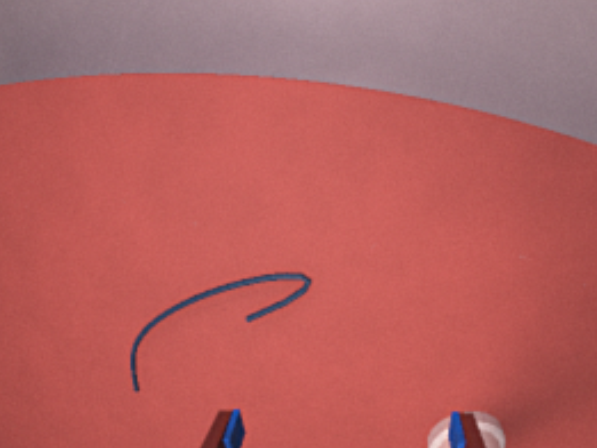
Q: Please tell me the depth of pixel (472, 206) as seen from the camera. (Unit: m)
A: 0.333 m.
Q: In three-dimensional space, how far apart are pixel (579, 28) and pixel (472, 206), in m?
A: 0.812 m.
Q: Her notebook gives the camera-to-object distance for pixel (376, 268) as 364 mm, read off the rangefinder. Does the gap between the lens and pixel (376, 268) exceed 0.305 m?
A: Yes.
